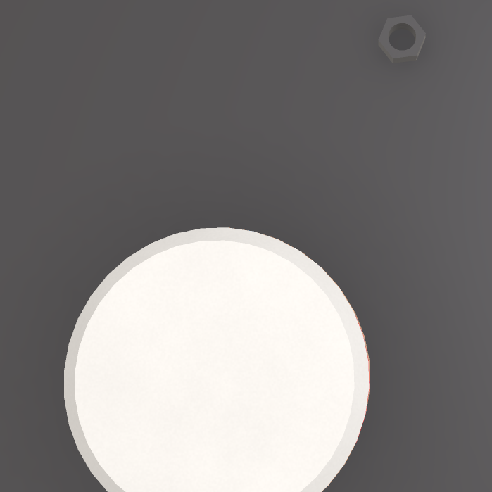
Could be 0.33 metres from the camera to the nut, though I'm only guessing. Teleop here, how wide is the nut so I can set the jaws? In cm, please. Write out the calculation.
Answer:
Distance ~ 37.1 cm
Edges: (382, 31), (421, 47)
Span in the image = sqrt((421 - 382)**2 + (47 - 31)**2) = 42 px
Focal length ~ 1200 px
True span = distance * span in the image / focal length = 37.1 * 42 / 1200 = 1.3 cm
